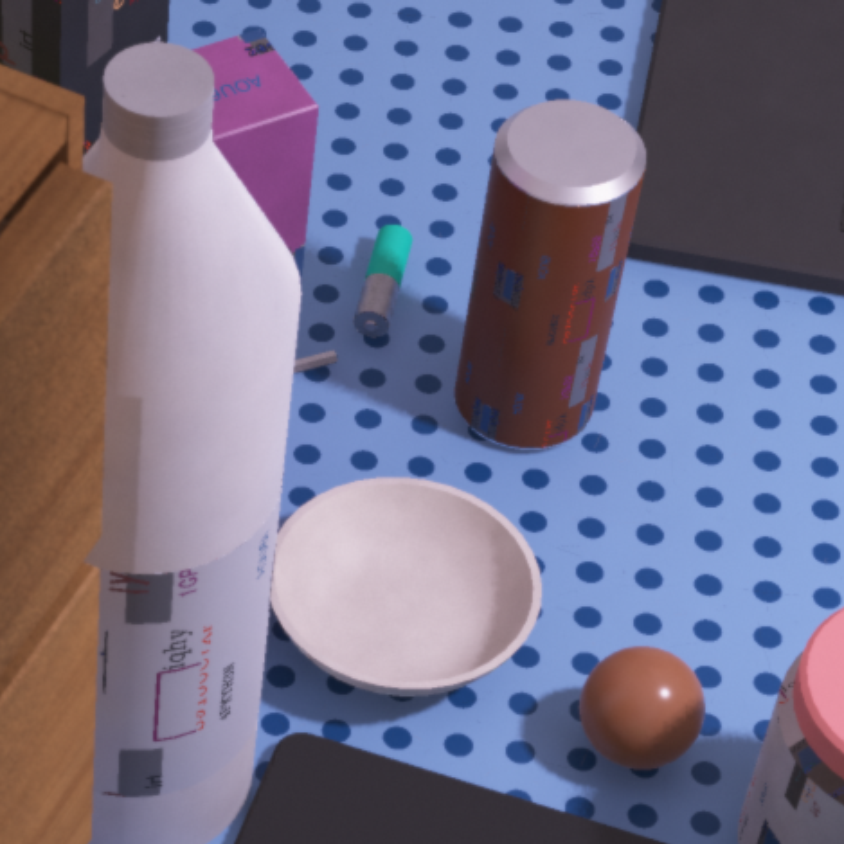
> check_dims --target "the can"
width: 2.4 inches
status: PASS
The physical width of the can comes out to 2.4 inches.
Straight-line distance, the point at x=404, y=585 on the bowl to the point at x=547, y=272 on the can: 5.8 inches.
